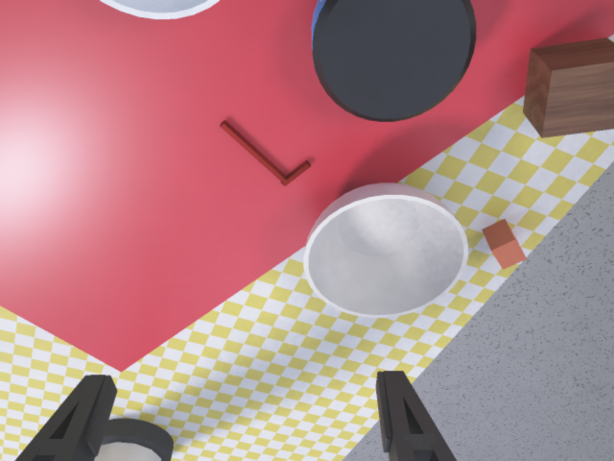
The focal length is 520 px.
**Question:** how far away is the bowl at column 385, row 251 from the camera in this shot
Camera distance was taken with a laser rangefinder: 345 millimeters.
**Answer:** 345 millimeters.

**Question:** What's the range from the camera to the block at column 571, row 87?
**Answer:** Approximately 247 millimeters.

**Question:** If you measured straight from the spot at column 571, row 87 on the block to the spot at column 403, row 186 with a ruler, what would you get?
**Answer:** Approximately 93 millimeters.

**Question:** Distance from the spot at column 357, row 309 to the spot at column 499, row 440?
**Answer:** Approximately 1539 millimeters.

